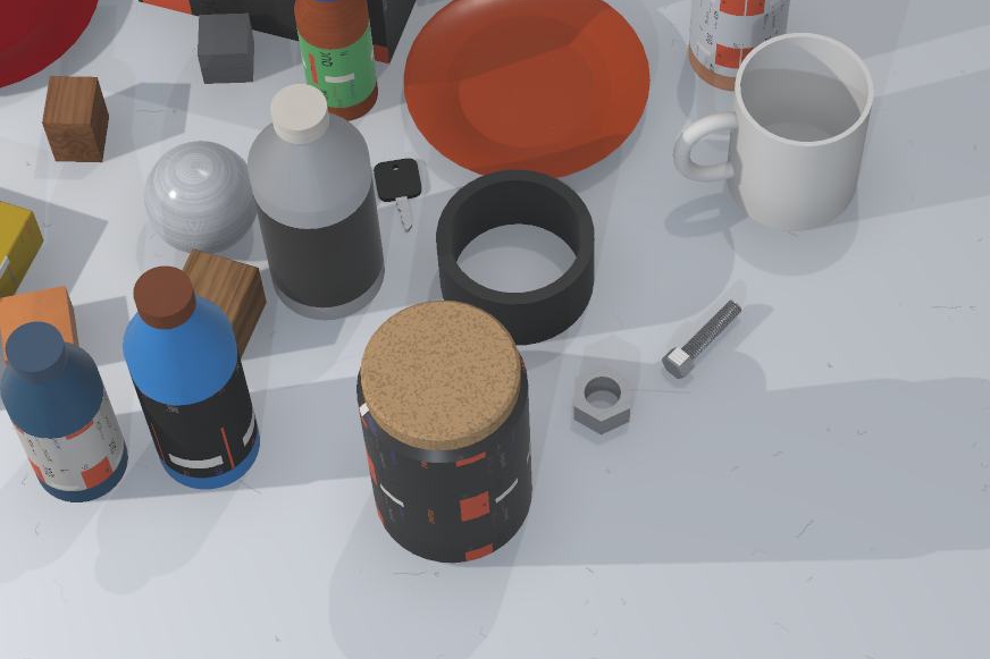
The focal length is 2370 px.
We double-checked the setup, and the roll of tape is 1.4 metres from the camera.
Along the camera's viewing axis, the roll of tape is 1.4 metres out.
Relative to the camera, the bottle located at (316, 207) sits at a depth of 1.3 metres.
